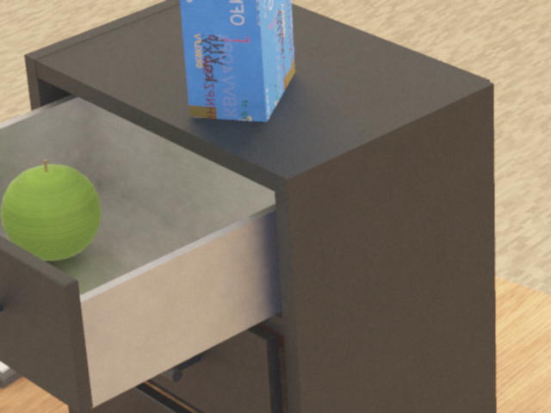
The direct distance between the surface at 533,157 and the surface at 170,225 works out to 276 centimeters.
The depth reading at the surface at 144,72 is 173 centimeters.
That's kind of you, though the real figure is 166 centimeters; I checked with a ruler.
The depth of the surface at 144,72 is 166 centimeters.
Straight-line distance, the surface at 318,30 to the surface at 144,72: 15 centimeters.
